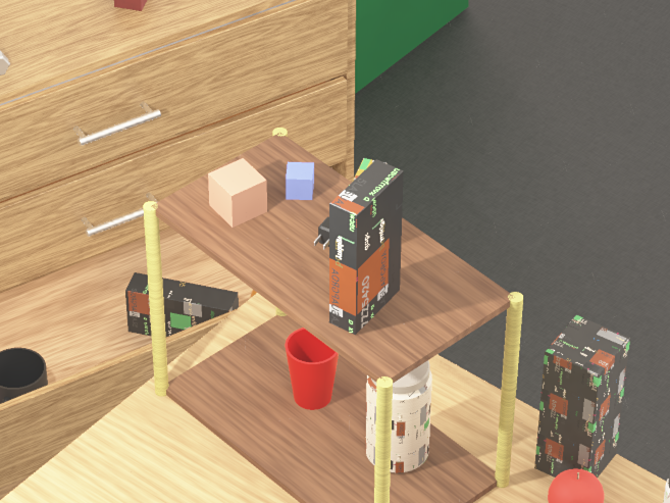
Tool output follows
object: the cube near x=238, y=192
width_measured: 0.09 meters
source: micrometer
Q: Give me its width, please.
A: 0.09 meters
